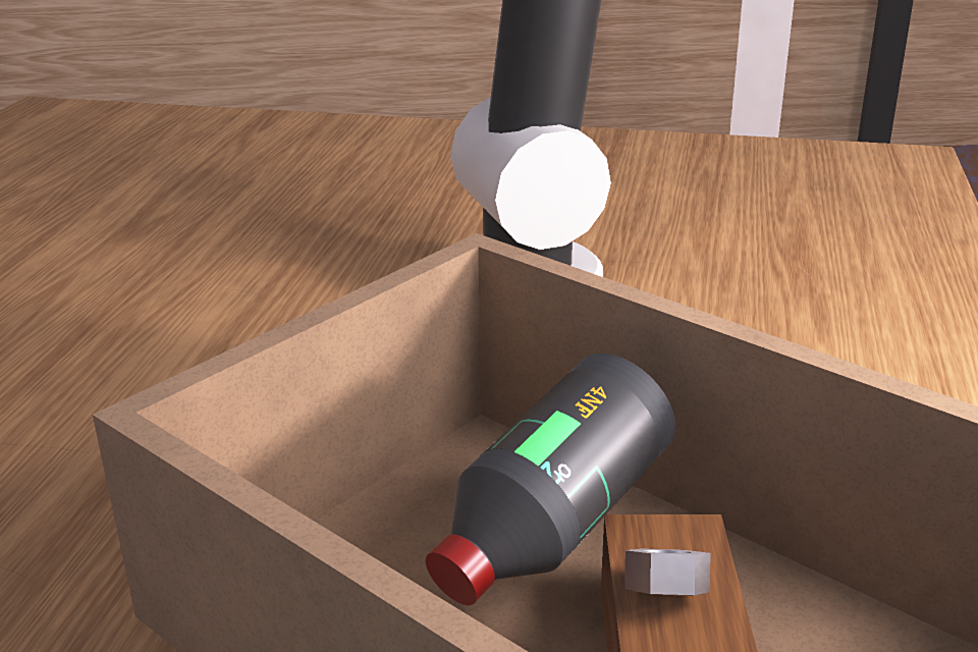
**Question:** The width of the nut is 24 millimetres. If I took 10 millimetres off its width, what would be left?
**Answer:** That comes to 14 millimetres.

